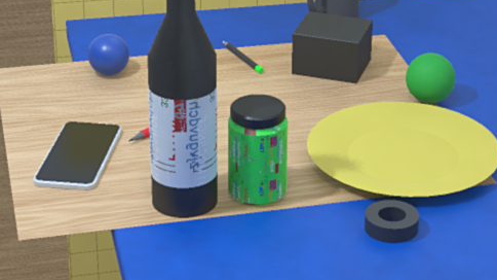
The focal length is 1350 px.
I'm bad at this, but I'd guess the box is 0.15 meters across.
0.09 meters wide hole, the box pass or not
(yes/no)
No
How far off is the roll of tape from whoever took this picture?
Approximately 1.51 meters
